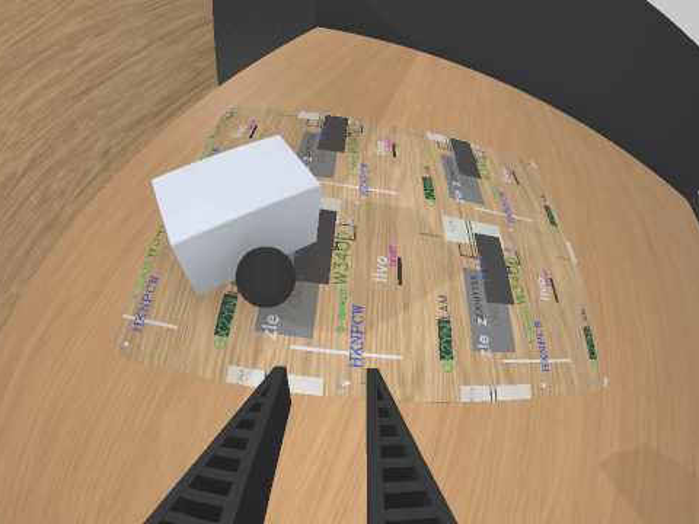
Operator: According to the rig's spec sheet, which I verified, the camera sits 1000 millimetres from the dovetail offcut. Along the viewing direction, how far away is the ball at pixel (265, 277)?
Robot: 198 millimetres
